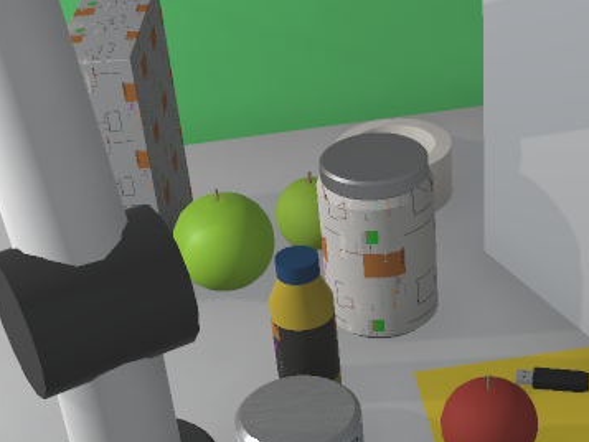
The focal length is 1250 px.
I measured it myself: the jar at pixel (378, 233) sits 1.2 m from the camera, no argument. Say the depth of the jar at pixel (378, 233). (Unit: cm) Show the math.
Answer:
Depth ≈ 120.0 cm, as given
So the depth is 120.0 cm.
